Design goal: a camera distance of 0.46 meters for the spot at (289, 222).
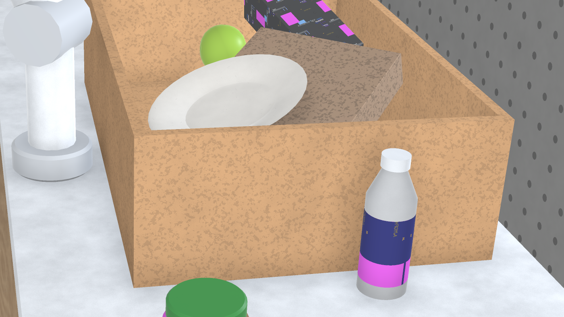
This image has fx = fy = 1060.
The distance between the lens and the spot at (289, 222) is 1.1 meters.
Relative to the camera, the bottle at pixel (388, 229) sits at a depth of 1.06 meters.
